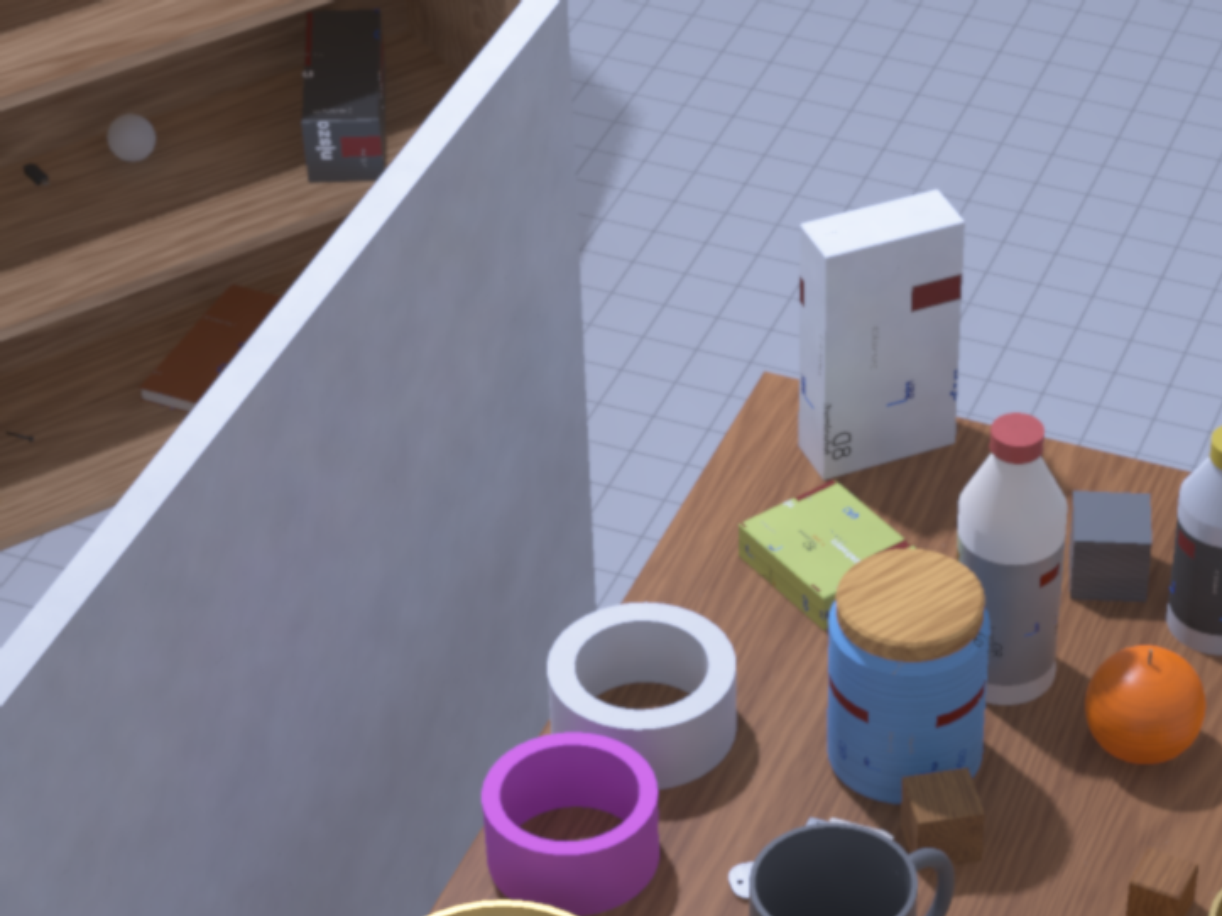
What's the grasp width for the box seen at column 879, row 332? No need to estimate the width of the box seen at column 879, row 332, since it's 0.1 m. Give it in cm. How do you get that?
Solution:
Physical size ≈ 10.0 cm (as stated)
So the width is 10.0 cm.
